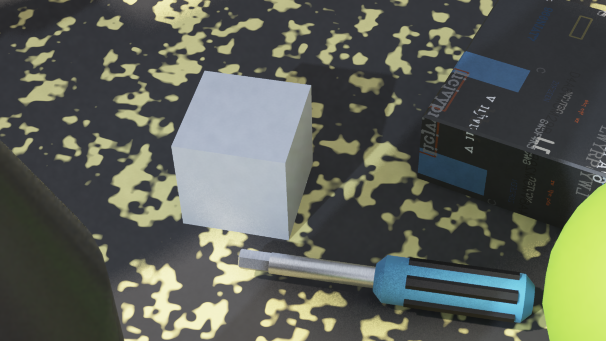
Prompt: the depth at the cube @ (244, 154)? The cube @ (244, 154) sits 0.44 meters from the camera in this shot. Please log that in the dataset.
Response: 0.44 meters

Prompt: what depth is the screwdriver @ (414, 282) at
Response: About 0.429 meters

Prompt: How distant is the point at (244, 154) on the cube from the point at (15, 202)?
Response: About 0.245 meters

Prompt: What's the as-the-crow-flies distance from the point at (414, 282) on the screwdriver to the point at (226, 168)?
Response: About 0.091 meters

